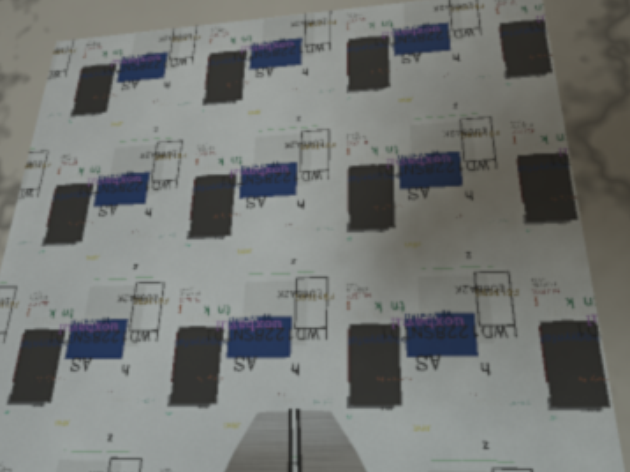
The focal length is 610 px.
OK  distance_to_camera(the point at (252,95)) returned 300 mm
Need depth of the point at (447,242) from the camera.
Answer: 255 mm
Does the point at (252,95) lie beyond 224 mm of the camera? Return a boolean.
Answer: True
